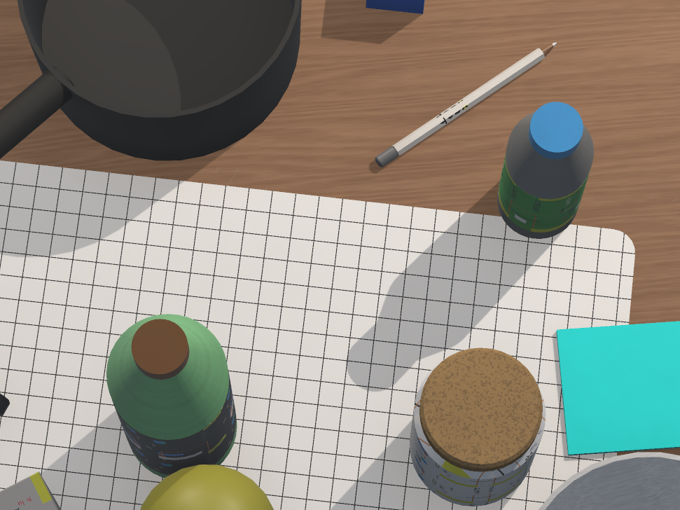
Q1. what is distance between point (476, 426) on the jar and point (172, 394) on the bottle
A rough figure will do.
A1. 0.2 m

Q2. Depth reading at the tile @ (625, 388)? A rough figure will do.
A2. 1.6 m

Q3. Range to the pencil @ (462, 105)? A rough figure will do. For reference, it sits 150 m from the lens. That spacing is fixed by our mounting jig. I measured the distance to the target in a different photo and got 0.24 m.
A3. That 150 m doesn't fit this picture. I'd estimate 1.7 m.

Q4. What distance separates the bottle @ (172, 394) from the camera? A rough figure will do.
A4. 1.5 m

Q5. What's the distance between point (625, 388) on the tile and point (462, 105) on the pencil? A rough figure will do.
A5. 0.2 m

